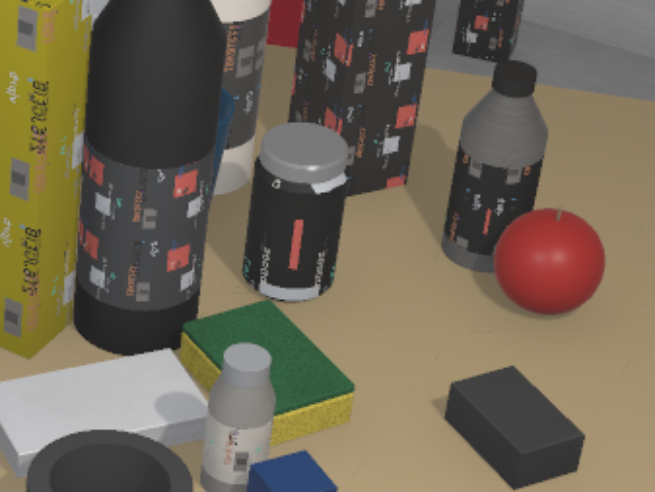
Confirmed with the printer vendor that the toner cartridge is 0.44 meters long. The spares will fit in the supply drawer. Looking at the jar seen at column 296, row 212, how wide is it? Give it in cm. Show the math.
Distance from the camera ≈ 176.4 cm
Opposite edges: (251, 205), (341, 218)
Size in pixels = √((341 − 251)² + (218 − 205)²) = 91 px
Focal length ≈ 2510 px
Actual size = distance from the camera × size in pixels / focal length = 176.4 × 91 / 2510 = 6.4 cm
